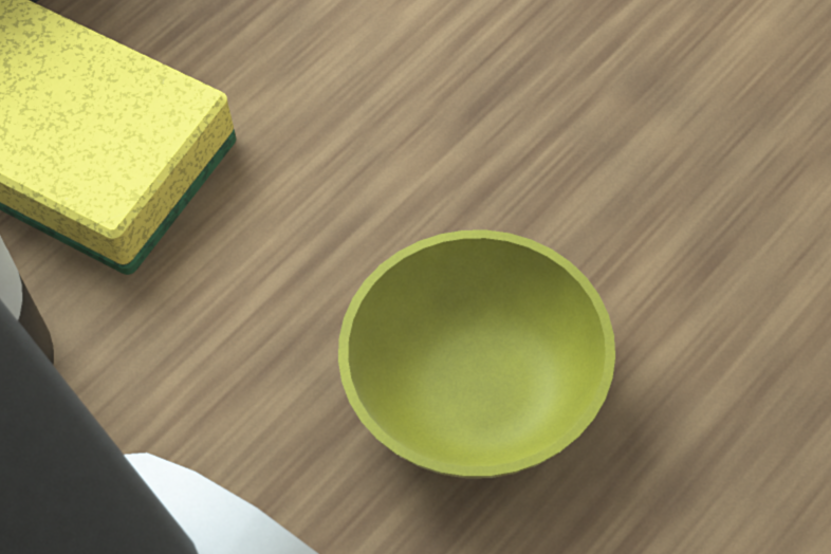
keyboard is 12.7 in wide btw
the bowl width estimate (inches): 3.3
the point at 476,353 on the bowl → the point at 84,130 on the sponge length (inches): 5.9
